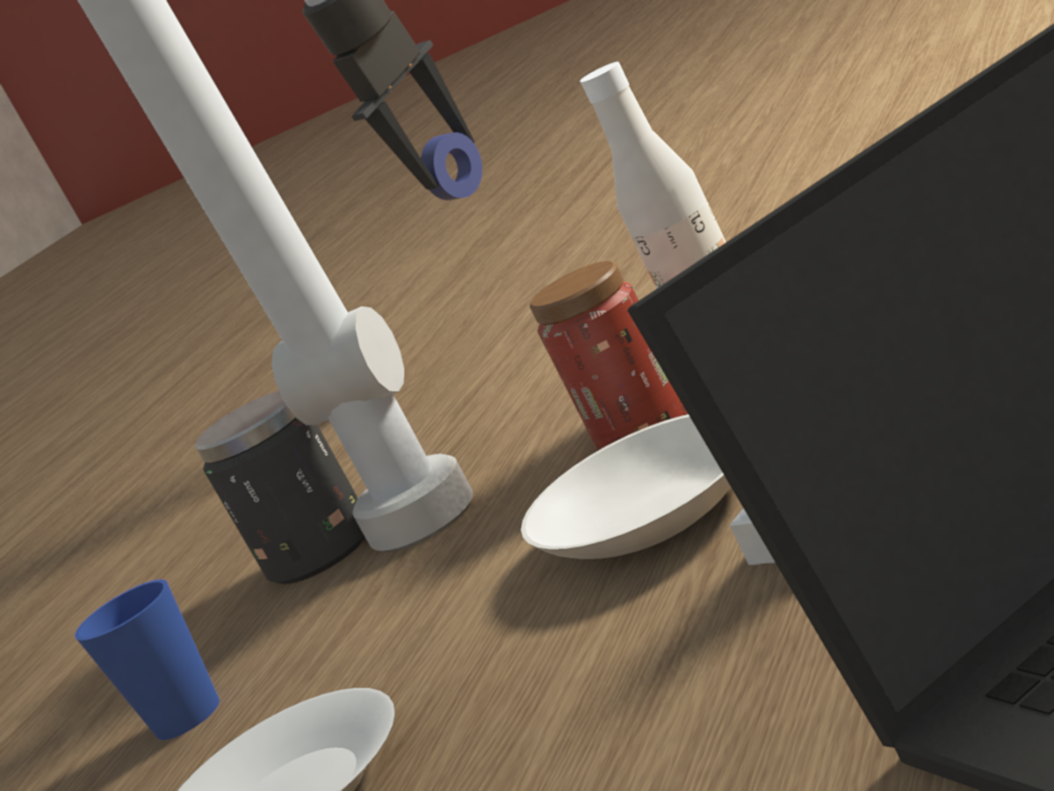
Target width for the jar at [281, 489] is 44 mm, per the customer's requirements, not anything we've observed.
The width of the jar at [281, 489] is 87 mm.
